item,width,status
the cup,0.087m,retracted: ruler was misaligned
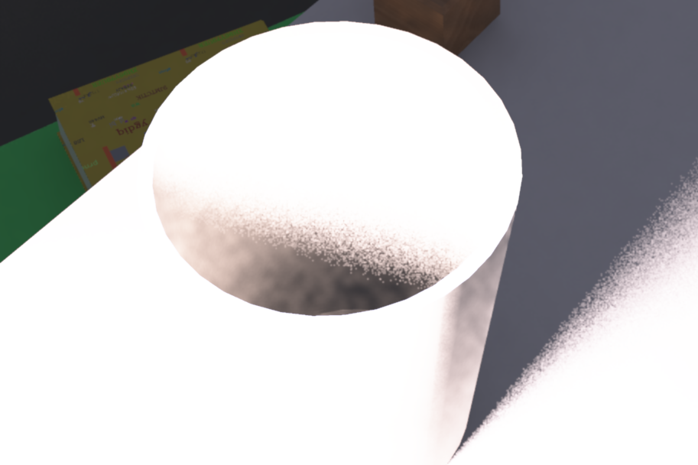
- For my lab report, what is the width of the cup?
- About 0.073m.
